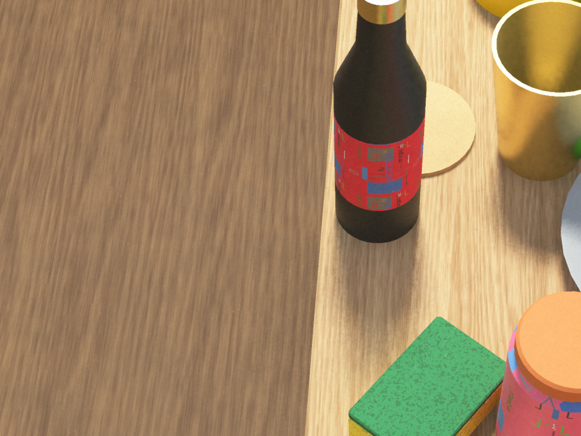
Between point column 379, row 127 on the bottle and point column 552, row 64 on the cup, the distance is 187 mm.
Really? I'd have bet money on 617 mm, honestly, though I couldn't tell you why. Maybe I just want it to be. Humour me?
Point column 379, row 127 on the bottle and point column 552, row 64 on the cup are 187 mm apart.
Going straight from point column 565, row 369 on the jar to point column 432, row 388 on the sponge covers 123 mm.
